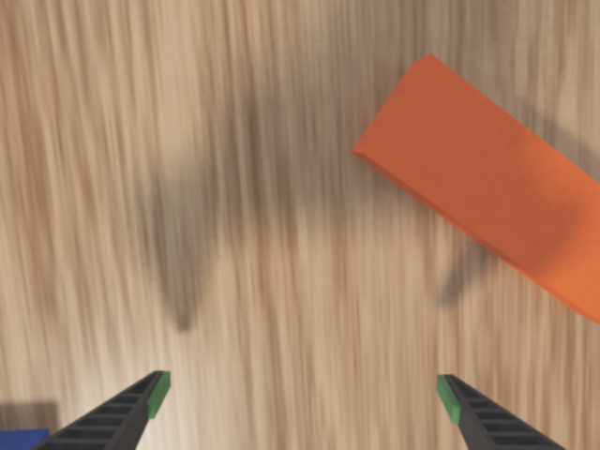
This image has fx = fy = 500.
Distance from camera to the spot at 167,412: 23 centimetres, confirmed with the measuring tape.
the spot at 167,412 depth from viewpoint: 23 centimetres
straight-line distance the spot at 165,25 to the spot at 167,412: 17 centimetres
